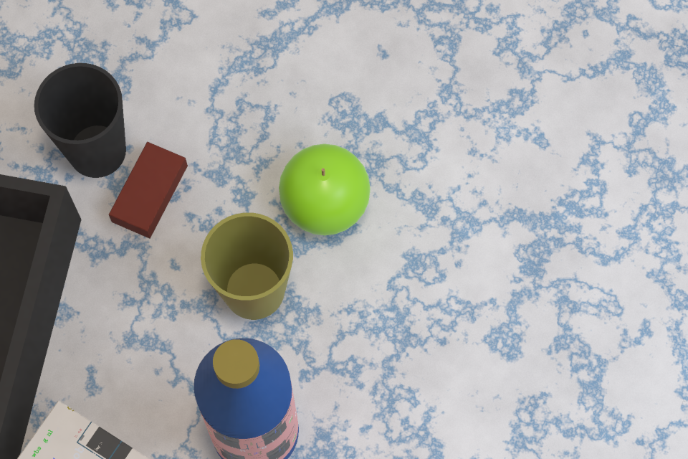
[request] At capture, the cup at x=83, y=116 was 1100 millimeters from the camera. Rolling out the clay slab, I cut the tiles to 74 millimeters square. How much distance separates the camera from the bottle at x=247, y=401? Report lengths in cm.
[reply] 91.7 centimetres from the camera.
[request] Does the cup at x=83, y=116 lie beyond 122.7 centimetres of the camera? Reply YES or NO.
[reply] NO.
